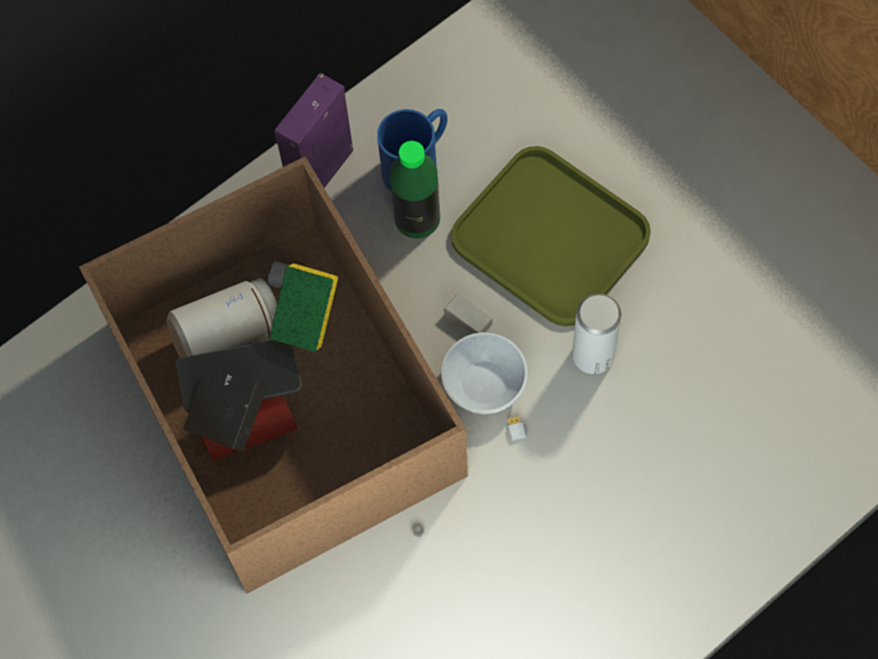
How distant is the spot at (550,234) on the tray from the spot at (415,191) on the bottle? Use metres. I get 0.2 m.
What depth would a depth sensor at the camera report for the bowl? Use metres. About 2.2 m from the camera.
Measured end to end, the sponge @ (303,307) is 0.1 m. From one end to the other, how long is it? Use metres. 0.1 m end to end.
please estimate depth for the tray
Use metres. Depth: 2.4 m.
